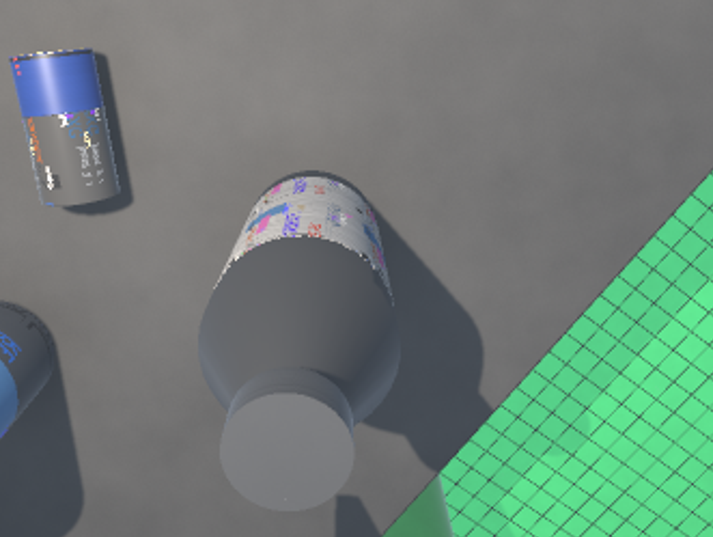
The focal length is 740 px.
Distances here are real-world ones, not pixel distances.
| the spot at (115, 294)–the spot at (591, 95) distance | 234 mm. |
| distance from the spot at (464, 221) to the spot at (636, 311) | 1099 mm. |
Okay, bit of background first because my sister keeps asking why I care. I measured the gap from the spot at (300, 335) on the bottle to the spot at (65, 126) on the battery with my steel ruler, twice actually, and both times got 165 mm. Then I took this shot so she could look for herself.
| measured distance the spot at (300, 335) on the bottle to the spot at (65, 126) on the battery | 165 mm. |
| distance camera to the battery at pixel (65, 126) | 293 mm. |
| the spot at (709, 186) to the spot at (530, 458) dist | 582 mm. |
